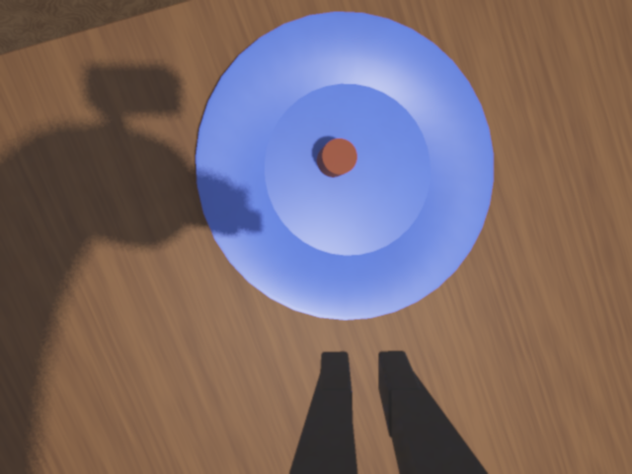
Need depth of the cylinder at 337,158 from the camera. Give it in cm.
34 cm.

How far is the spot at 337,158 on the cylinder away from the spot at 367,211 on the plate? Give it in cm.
6 cm.

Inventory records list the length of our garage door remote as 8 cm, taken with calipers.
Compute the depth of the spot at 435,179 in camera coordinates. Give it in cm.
38 cm.

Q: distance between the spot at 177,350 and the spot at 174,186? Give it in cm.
14 cm.

